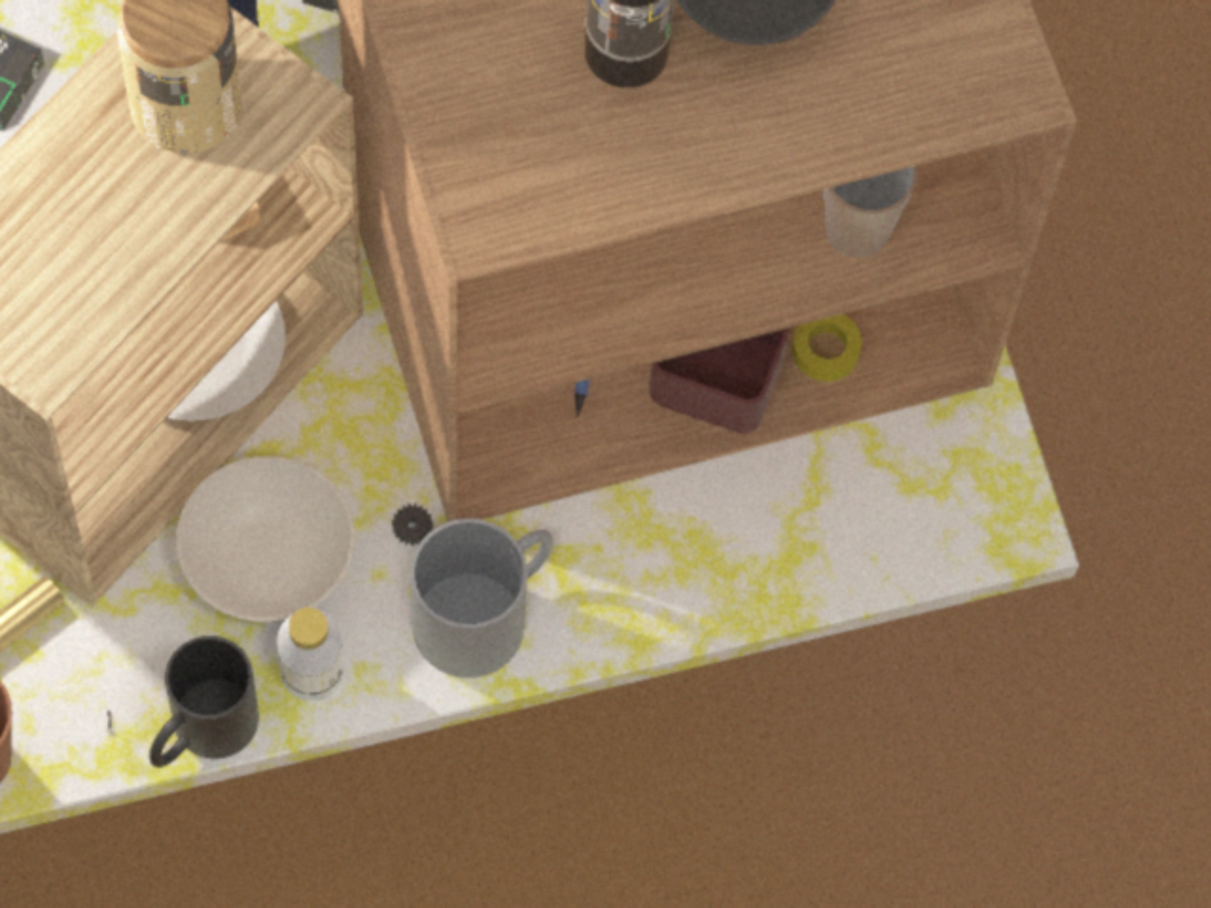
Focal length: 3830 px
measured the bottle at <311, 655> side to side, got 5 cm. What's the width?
Using the given value, 5 cm.
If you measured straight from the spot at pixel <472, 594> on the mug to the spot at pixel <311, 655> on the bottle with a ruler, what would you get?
18 cm
